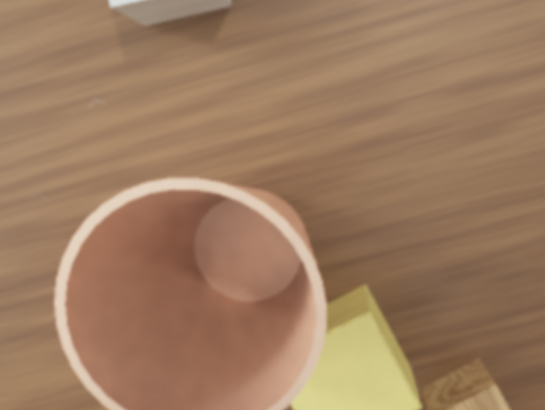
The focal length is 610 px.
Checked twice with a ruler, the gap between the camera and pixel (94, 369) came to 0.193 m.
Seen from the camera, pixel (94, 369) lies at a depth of 0.193 m.
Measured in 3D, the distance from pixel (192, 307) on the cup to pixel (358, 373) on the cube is 0.078 m.
